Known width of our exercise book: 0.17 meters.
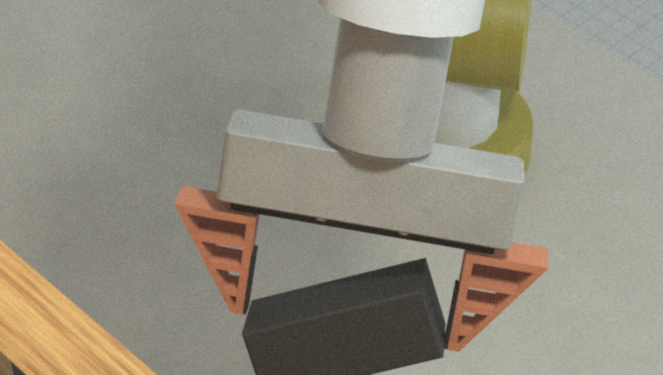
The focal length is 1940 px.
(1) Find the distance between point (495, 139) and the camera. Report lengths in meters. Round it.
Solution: about 1.28 meters
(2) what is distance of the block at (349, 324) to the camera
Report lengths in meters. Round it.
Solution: about 0.79 meters
